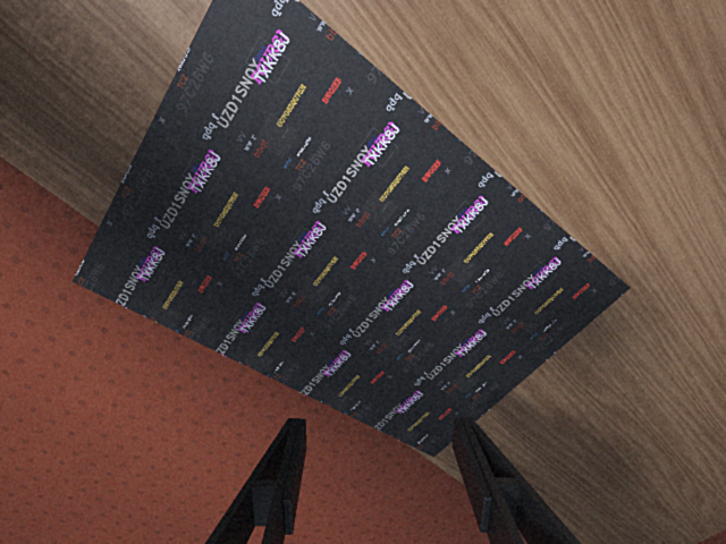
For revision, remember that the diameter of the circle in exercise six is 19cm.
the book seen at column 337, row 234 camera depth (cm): 19
